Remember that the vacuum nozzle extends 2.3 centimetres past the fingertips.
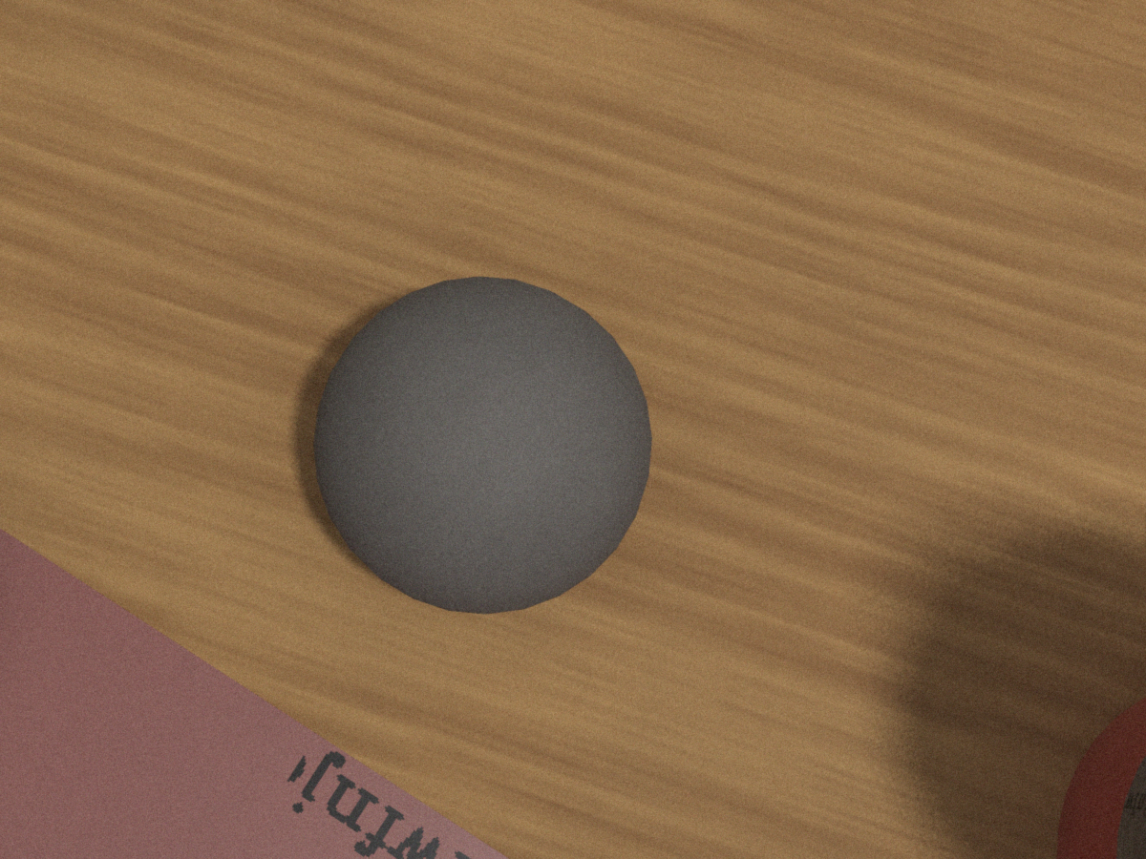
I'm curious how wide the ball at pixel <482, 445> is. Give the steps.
Distance ≈ 32.9 cm
Edge pixels: (339, 359), (626, 531)
Span in the image = √((626 - 339)² + (531 - 359)²) = 335 px
Focal length ≈ 1720 px
Actual span = distance · span in the image / focal length = 32.9 · 335 / 1720 = 6.4 cm
